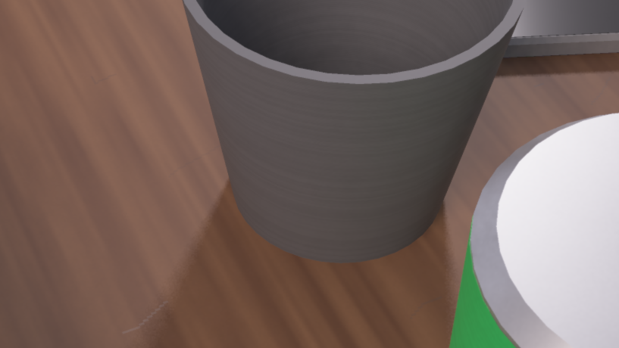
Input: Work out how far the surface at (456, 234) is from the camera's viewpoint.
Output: 0.379 meters
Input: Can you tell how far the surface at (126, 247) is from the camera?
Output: 0.372 meters
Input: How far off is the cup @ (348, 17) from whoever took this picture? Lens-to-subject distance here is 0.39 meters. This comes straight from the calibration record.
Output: 0.39 meters
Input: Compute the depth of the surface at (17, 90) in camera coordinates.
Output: 0.417 meters
